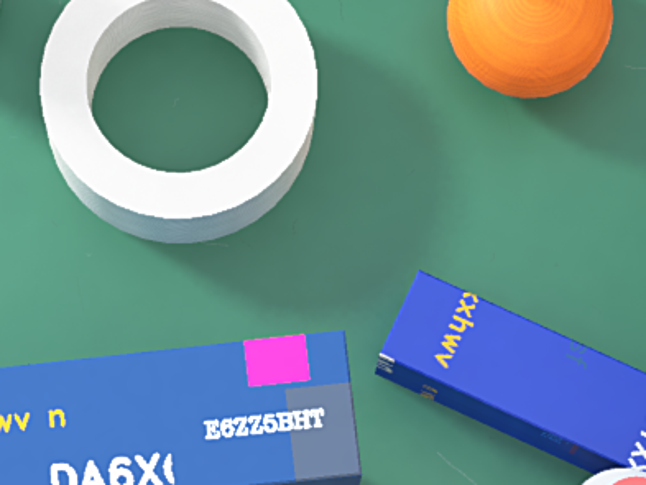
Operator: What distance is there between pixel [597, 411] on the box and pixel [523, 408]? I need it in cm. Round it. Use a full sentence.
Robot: From pixel [597, 411] on the box to pixel [523, 408] it is 3 centimeters.
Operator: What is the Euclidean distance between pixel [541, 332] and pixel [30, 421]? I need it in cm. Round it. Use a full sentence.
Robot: Pixel [541, 332] and pixel [30, 421] are 30 centimeters apart.
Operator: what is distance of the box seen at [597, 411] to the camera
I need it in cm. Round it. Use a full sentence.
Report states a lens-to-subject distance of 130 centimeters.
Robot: The camera depth at the box seen at [597, 411] is 130 centimeters.
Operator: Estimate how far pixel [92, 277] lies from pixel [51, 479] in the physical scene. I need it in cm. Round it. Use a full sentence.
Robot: Taking depth into account, pixel [51, 479] and pixel [92, 277] are 30 centimeters apart.
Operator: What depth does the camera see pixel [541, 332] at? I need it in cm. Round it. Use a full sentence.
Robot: Relative to the camera, pixel [541, 332] sits at a depth of 131 centimeters.
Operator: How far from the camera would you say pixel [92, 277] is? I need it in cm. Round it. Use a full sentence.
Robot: The camera depth at pixel [92, 277] is 135 centimeters.
